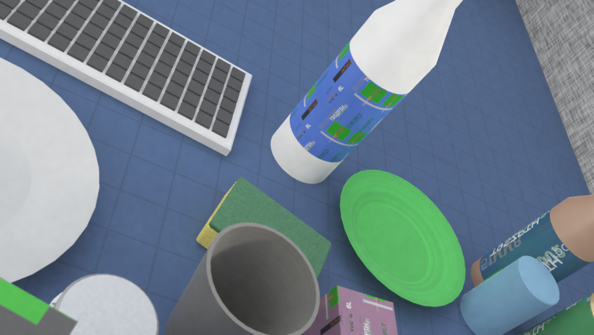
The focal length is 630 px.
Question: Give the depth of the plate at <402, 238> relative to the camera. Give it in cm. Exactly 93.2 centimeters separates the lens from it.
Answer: 93.2 centimeters

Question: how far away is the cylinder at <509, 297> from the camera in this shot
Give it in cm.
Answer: 84.8 centimeters

